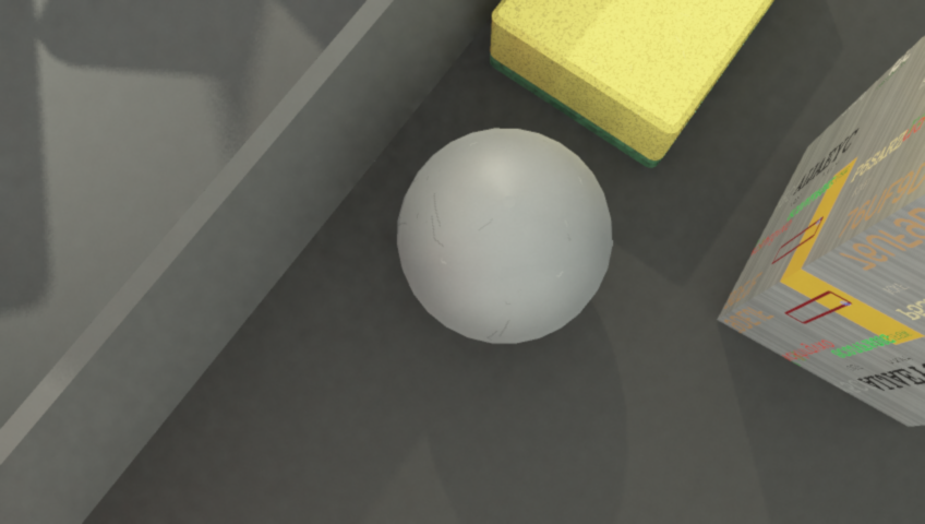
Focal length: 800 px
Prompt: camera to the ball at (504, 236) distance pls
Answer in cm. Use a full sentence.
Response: The camera depth at the ball at (504, 236) is 21.7 cm.

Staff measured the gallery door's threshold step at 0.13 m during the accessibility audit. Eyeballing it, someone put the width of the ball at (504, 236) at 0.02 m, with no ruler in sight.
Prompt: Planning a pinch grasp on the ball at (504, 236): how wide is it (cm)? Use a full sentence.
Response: For the ball at (504, 236), the width is 6.3 cm.

